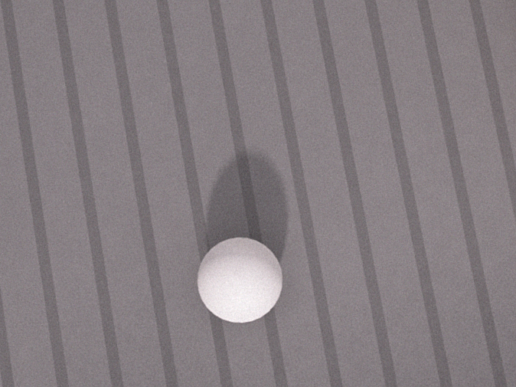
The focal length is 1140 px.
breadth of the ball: 3.4 centimeters
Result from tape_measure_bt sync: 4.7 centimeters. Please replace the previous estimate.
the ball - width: 4.7 centimeters
